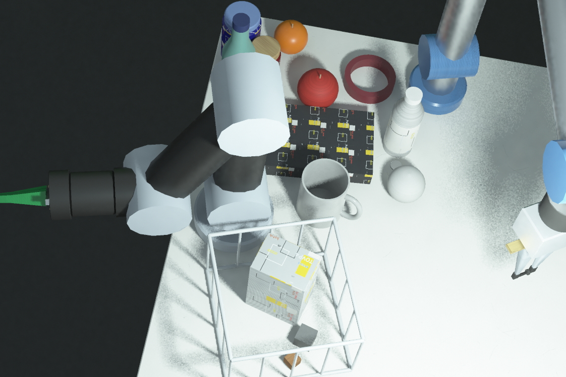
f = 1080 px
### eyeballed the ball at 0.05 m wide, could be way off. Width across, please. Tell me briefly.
I'd put it at 0.07 m.

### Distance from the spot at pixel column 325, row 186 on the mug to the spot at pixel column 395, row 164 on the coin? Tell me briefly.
Looks like 0.14 m.

